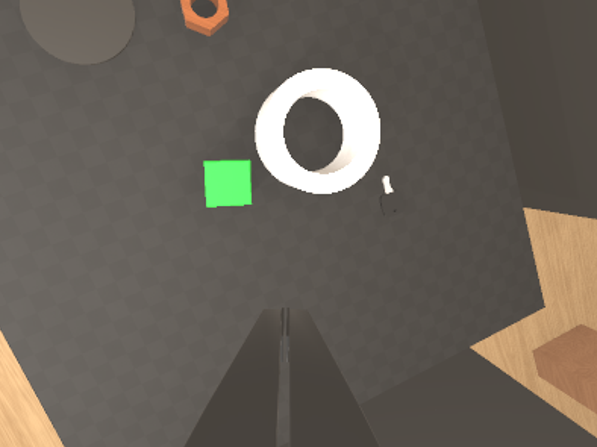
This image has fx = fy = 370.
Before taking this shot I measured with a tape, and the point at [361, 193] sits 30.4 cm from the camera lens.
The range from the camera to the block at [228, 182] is 24.5 cm.
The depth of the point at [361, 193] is 30.4 cm.
